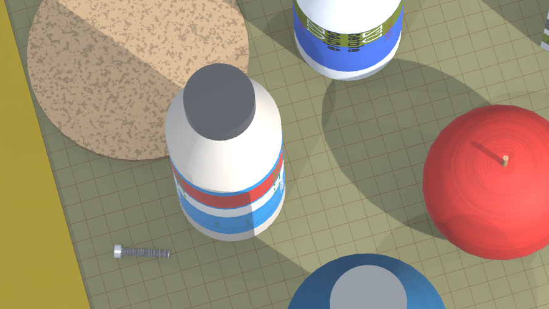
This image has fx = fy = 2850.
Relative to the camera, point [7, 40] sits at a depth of 2.05m.
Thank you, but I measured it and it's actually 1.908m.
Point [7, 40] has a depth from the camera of 1.908m.
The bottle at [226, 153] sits 1.122m from the camera.
